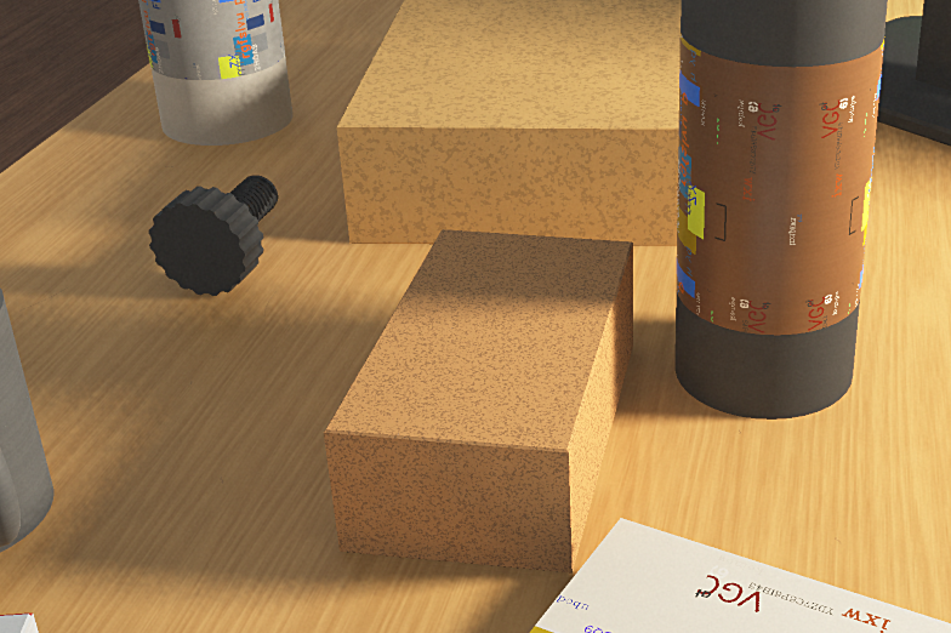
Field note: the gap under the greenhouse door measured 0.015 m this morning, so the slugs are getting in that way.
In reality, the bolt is 0.046 m wide.
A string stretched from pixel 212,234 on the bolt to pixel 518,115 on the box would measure 0.153 m.
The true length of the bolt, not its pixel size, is 0.07 m.
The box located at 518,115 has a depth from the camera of 0.659 m.
